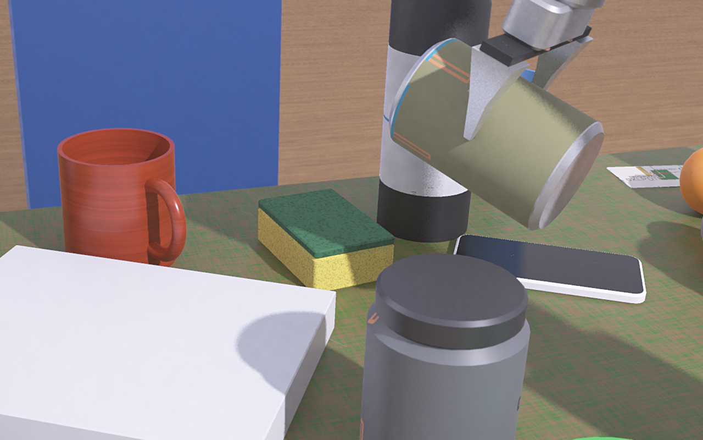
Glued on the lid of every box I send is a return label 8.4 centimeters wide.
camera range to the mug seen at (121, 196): 65.2 centimeters
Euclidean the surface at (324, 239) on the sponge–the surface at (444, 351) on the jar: 25.8 centimeters
